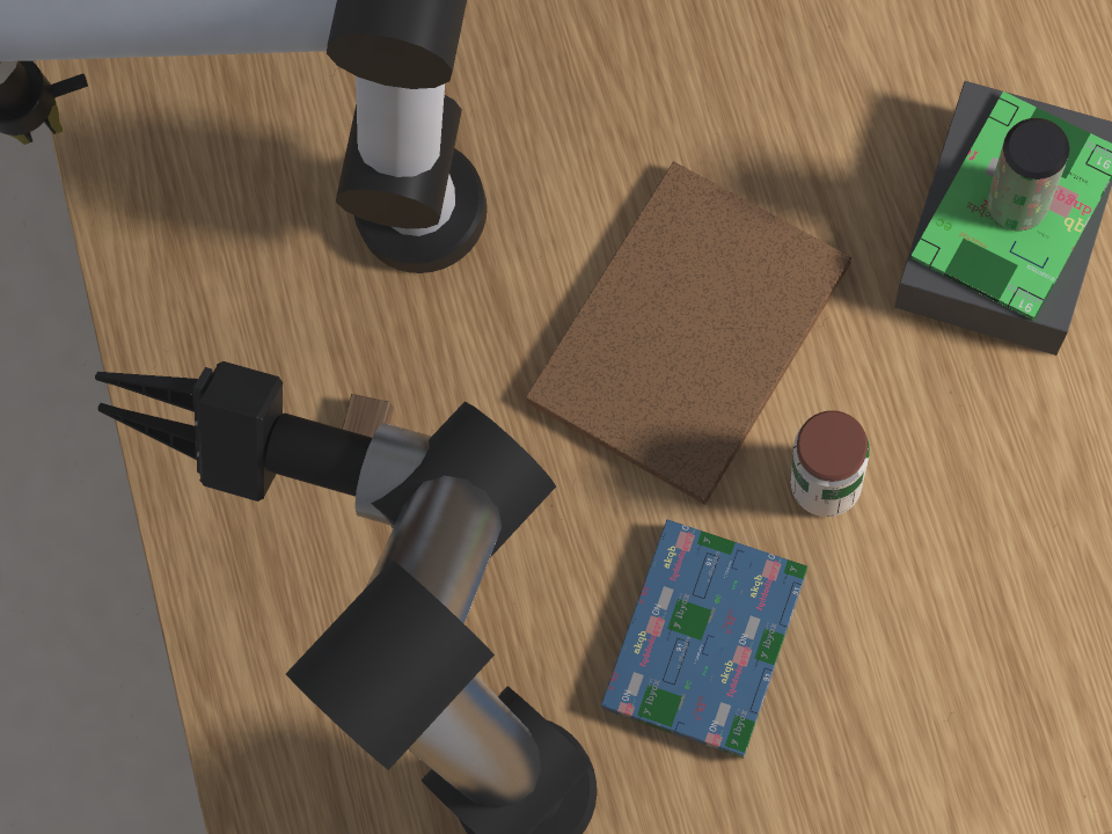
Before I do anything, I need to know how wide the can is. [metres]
Approx. 0.05m.
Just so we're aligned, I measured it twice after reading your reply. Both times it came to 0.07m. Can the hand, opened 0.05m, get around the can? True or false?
False.
